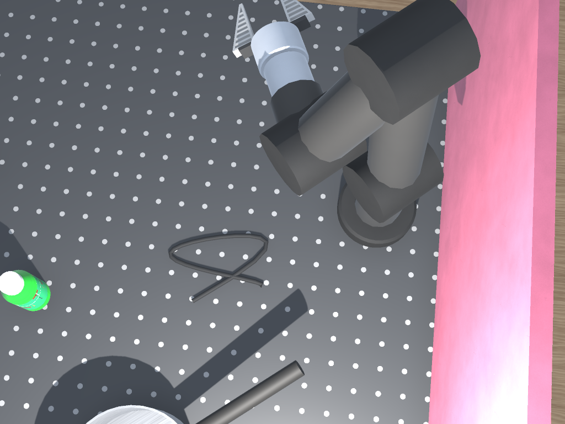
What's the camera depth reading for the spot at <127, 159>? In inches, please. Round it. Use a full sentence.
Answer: Relative to the camera, the spot at <127, 159> sits at a depth of 46 inches.
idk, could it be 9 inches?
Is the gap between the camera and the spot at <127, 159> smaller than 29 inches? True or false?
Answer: false
